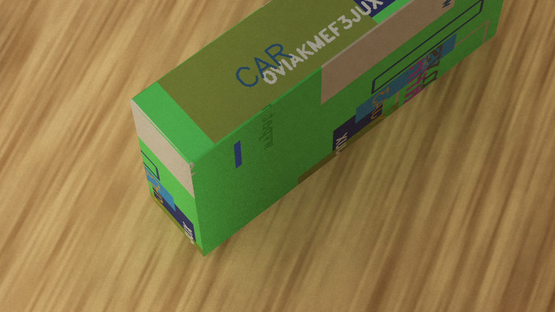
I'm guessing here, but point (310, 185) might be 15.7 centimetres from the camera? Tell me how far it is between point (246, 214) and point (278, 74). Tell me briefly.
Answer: As the crow flies, point (246, 214) to point (278, 74) is 9 centimetres.
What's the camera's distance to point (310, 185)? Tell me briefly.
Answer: The depth of point (310, 185) is 66.1 centimetres.
